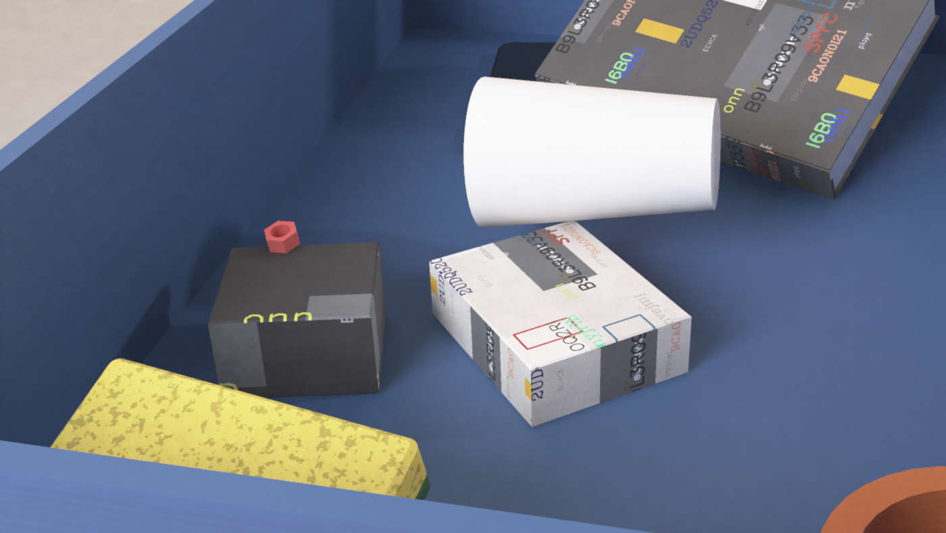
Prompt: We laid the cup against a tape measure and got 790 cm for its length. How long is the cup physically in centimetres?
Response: 790 cm can't be right. It looks like about 10.7 cm.

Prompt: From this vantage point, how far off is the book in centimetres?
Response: 62.9 cm

